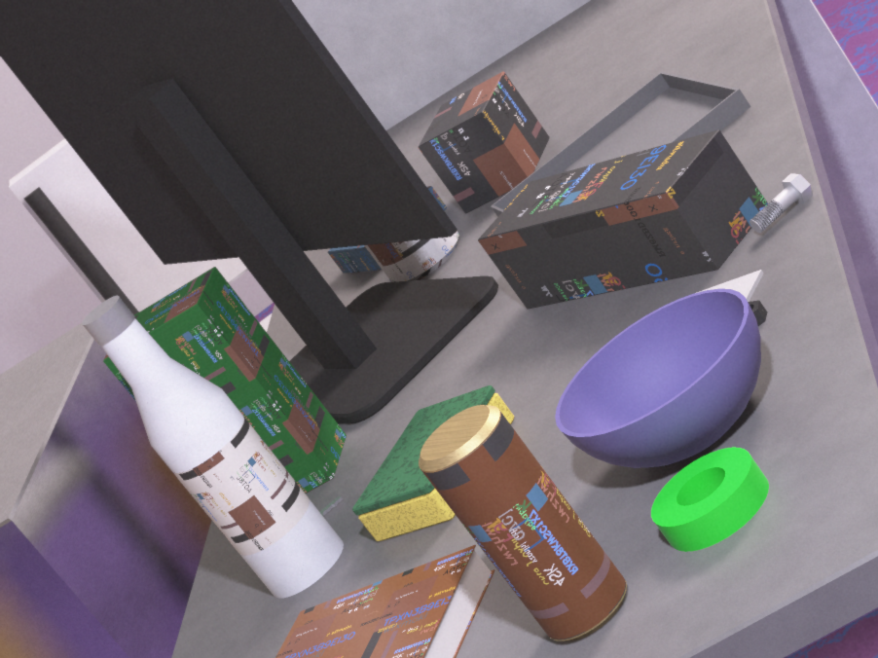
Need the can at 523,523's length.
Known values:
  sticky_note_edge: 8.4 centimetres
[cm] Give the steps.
Distance from the camera: about 122.1 cm
Opposite edges: (446, 422), (601, 627)
Apparent size = sqrt((601 - 446)^2 + (627 - 422)^2) = 257 px
Focal length: about 2250 px
Real size = distance from the camera * apparent size / focal length = 122.1 * 257 / 2250 = 13.9 cm
